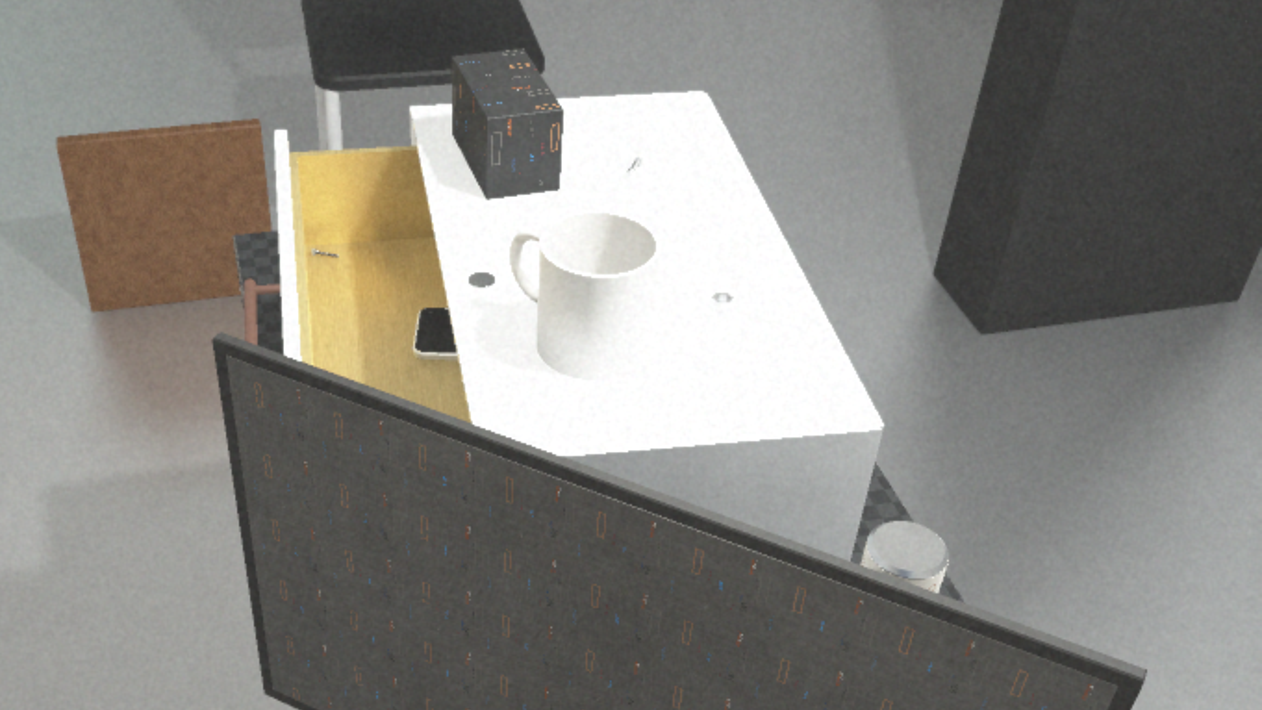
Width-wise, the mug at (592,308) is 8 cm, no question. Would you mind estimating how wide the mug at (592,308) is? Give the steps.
Real size ≈ 8.0 cm (your figure)
Answer: 8.0 cm
